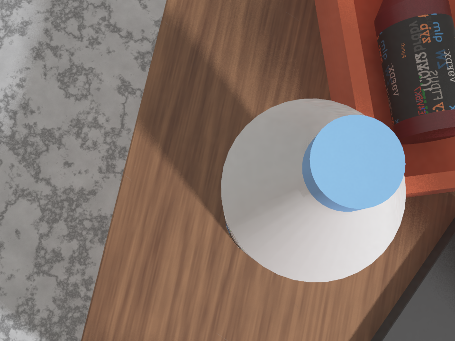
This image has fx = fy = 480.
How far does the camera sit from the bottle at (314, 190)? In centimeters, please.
15.7
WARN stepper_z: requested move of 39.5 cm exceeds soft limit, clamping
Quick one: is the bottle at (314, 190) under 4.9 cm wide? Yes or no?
No
